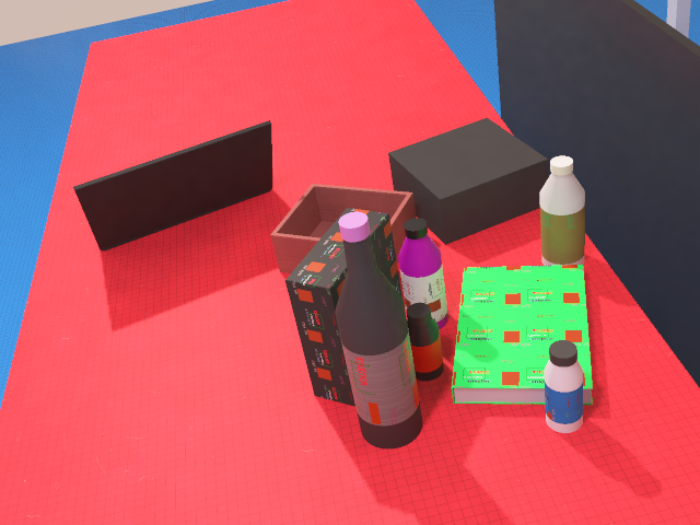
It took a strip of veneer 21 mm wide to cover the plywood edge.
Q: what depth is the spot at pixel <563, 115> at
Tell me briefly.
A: Somewhere near 2118 mm.
